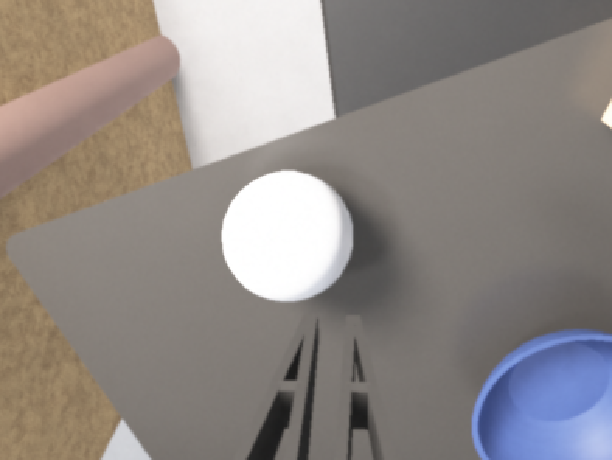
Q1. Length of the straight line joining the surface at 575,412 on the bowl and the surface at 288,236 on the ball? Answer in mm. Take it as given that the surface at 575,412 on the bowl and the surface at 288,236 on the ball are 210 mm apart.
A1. 210 mm

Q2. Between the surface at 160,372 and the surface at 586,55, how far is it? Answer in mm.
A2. ~272 mm

